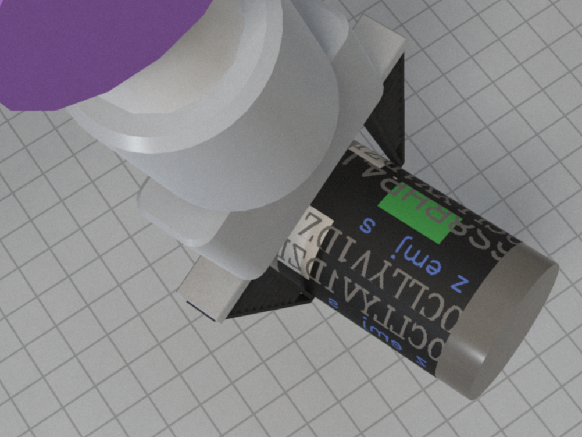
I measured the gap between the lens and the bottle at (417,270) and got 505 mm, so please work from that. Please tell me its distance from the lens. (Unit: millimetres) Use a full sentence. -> The bottle at (417,270) is at a depth of 505 mm.
